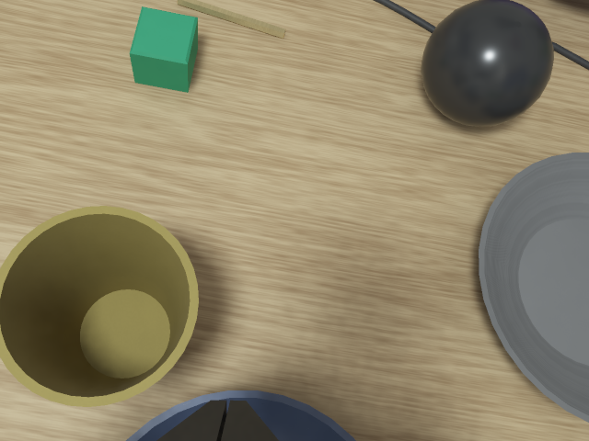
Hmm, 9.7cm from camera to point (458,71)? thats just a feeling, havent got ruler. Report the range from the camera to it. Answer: Roughly 28.5cm from the viewpoint.
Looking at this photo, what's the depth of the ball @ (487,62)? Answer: About 27.8cm.
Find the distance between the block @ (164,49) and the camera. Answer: About 28.4cm from the camera.
